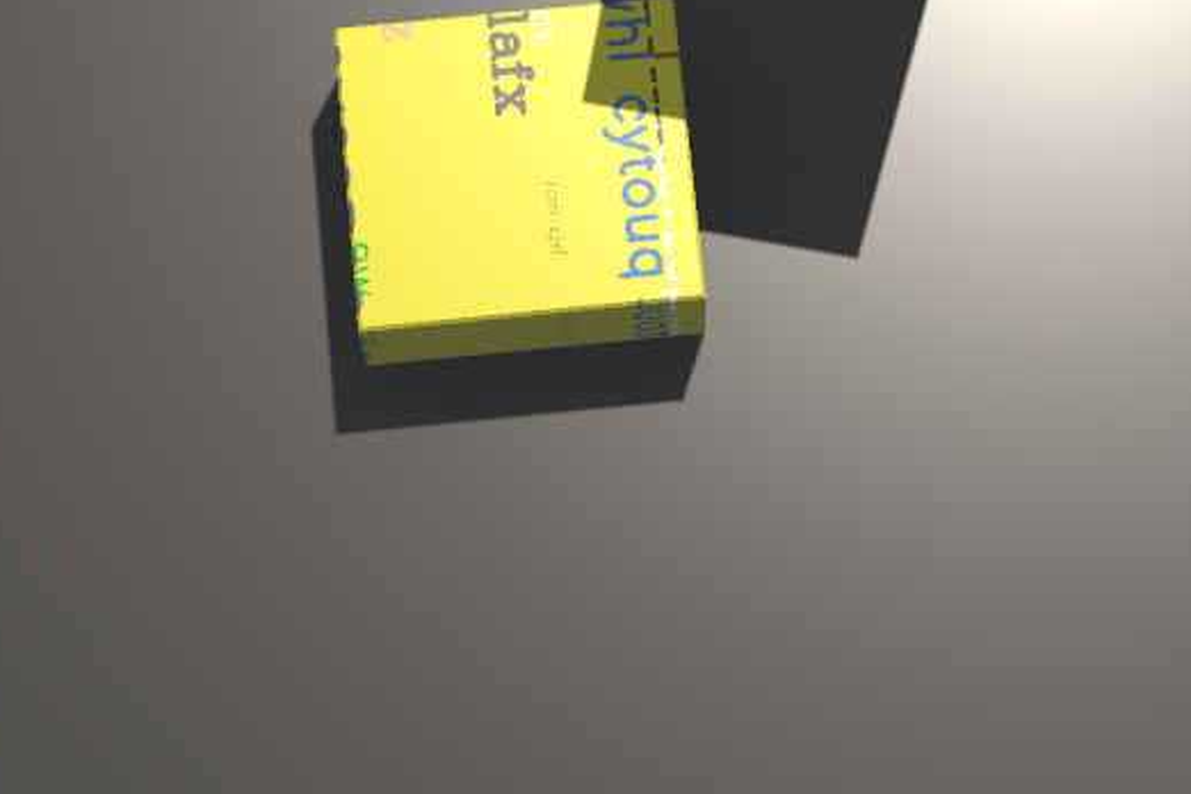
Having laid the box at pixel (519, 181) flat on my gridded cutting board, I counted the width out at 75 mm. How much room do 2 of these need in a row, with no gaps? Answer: That would be 150 mm.
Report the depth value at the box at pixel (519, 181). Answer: It's 942 mm away.
